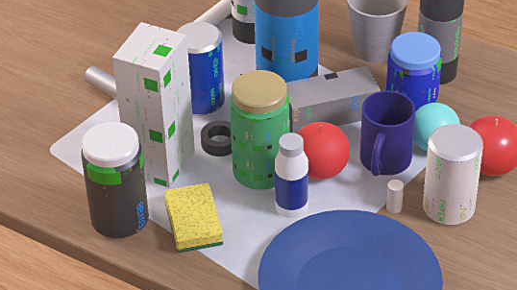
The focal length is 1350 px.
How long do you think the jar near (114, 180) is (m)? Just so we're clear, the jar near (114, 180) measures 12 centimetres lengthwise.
0.12
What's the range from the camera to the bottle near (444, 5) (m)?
1.42
